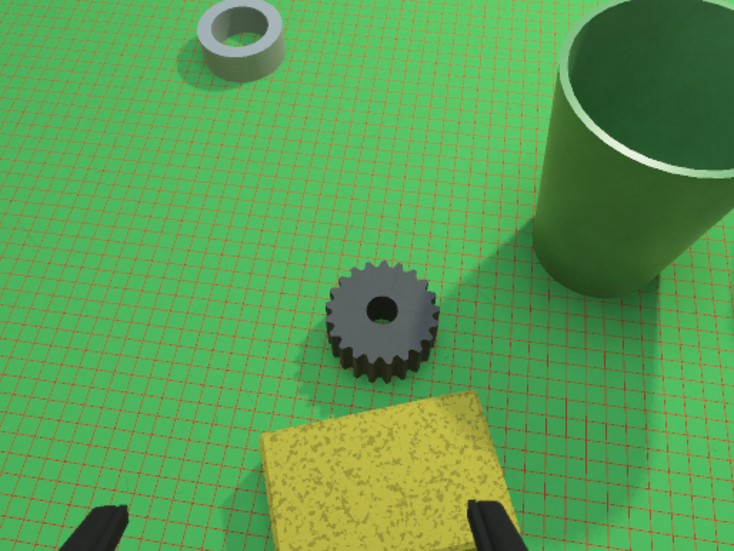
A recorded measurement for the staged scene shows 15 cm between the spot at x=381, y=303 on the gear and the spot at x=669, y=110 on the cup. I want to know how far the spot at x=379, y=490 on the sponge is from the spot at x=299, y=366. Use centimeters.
7.5 cm.

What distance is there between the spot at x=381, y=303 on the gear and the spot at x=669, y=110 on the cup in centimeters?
15 cm.

